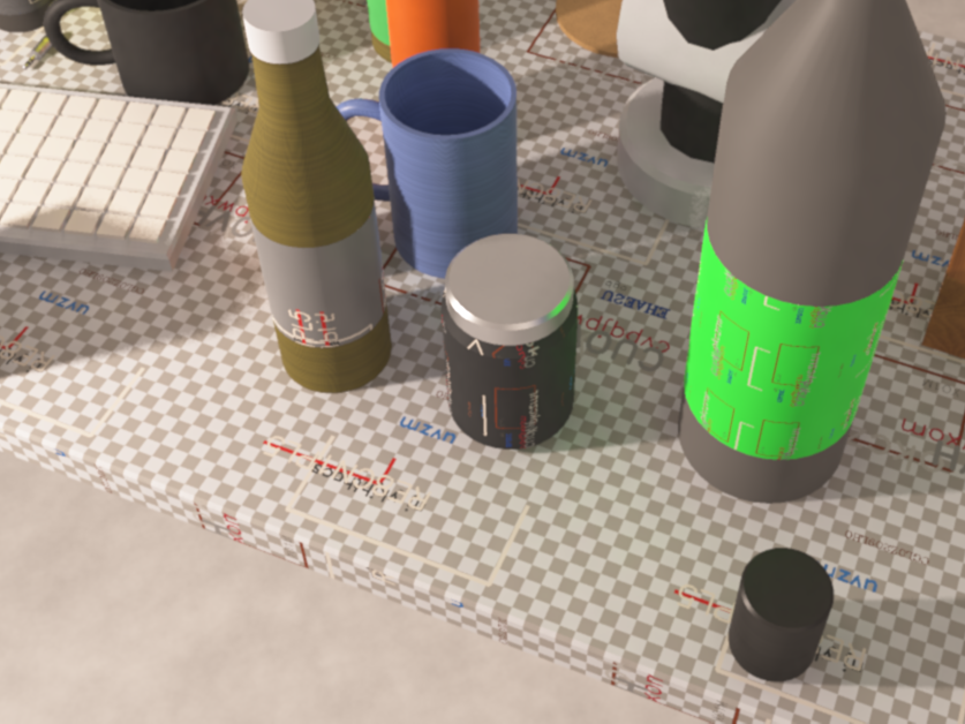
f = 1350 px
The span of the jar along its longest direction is 0.112 m.
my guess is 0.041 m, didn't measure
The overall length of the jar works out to 0.112 m.
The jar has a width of 0.063 m.
